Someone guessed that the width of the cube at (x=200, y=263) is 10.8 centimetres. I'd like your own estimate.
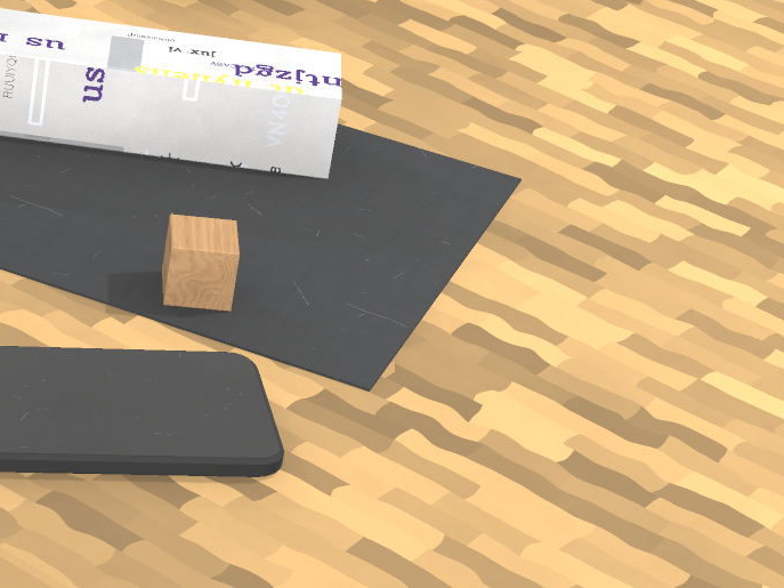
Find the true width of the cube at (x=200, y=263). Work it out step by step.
Depth ≈ 112.2 cm
Endpoints: (163, 259), (237, 266)
Size in the image = √((237 - 163)² + (266 - 259)²) = 74 px
Focal length ≈ 2840 px
Physical size = depth × size in the image / focal length = 112.2 × 74 / 2840 = 2.9 cm
